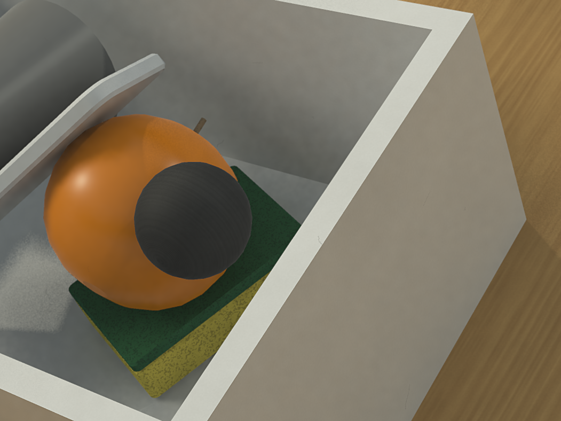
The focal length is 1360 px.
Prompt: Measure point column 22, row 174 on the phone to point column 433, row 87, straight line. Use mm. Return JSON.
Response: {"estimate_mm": 163}

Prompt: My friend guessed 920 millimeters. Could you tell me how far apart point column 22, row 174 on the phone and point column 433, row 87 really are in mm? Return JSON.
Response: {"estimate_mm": 163}

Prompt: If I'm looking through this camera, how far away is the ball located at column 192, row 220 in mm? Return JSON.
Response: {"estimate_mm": 471}

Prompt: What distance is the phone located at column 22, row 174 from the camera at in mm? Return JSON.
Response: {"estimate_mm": 525}

